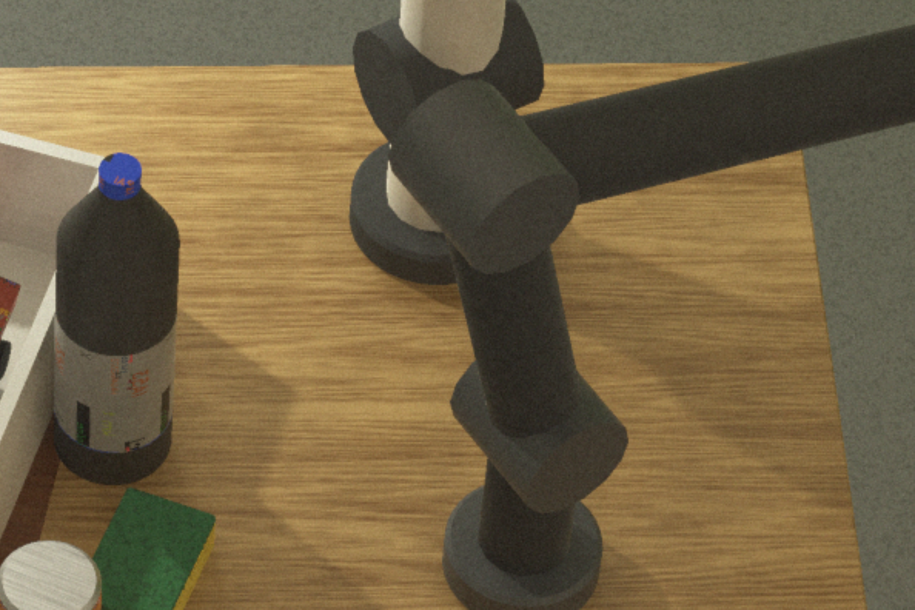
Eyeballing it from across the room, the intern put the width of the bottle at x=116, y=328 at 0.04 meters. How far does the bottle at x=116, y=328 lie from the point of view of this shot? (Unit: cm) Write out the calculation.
True size ≈ 8.6 cm
Opposite edges: (56, 317), (176, 319)
Size in the image = √((176 − 56)² + (319 − 317)²) = 120 px
Focal length ≈ 5360 px
Distance = focal length × true size / size in the image = 5360 × 8.6 / 120 = 384.1 cm
